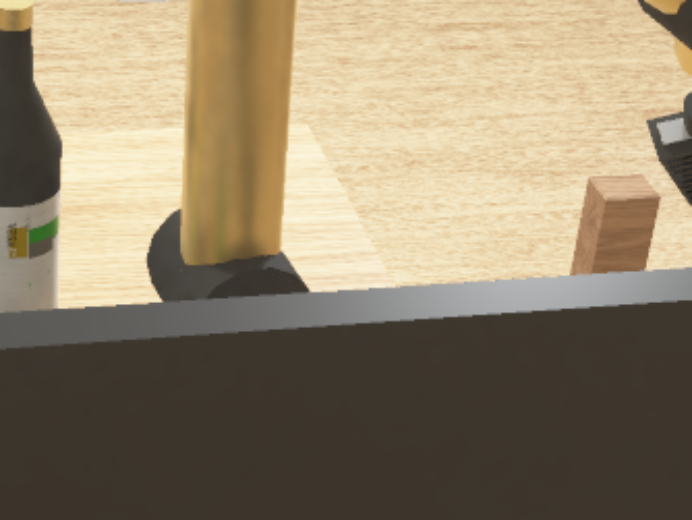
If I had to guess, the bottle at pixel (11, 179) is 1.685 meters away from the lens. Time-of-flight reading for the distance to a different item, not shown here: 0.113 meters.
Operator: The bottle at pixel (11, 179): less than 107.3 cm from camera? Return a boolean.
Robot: False
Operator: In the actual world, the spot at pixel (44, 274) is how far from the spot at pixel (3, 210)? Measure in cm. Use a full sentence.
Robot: The vector from the spot at pixel (44, 274) to the spot at pixel (3, 210) has a length of 7.1 cm.
